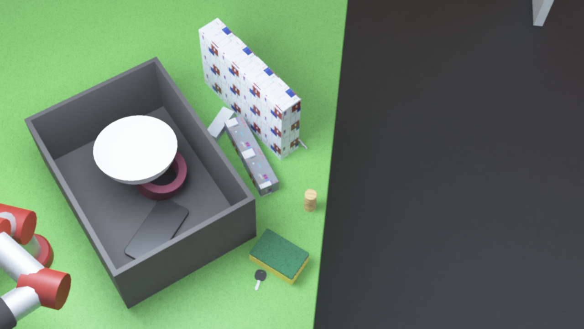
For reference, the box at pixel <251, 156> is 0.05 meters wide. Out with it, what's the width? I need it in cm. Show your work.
Real size = 5.0 cm (given)
No estimate is needed, so the answer is 5.0 cm.
